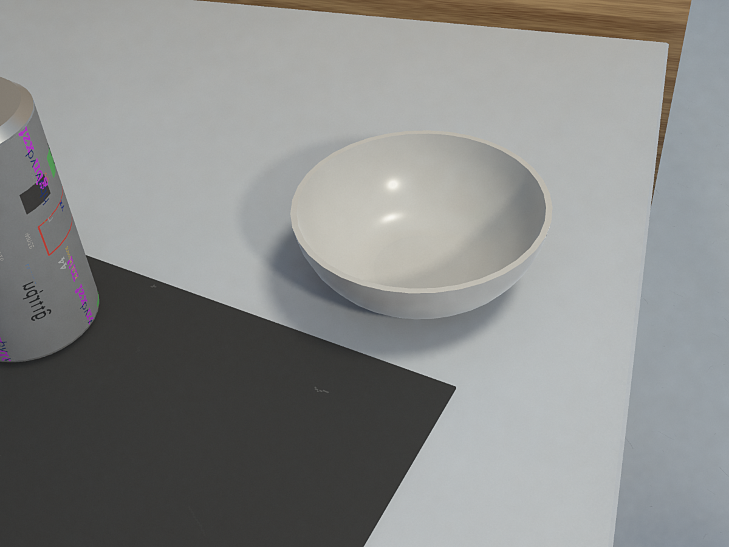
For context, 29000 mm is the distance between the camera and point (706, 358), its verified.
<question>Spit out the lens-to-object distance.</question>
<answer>That 29000 mm doesn't fit this picture. I'd estimate 1467 mm.</answer>
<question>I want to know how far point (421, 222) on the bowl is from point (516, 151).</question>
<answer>About 91 mm.</answer>
